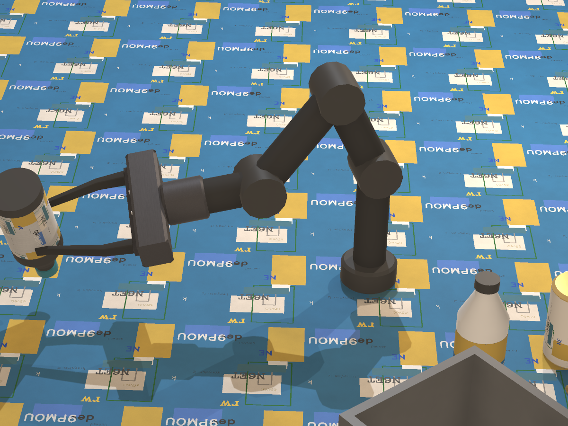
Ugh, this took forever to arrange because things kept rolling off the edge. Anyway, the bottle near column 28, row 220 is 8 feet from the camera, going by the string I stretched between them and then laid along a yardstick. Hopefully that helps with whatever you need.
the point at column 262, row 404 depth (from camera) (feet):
8
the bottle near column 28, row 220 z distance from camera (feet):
8
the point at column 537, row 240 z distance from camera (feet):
9
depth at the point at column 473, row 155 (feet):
10
